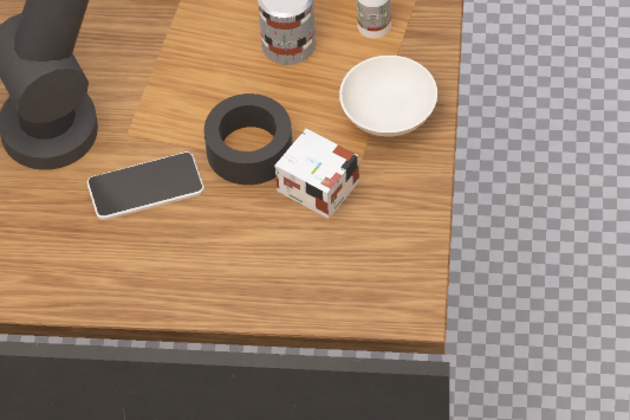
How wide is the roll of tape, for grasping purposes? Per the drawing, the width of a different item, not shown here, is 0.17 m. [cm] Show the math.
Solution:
Distance ≈ 367.6 cm
Edges: (206, 142), (291, 136)
Size in pixels = √((291 - 206)² + (142 - 136)²) = 85 px
Focal length ≈ 2810 px
Real size = distance × size in pixels / focal length = 367.6 × 85 / 2810 = 11.1 cm
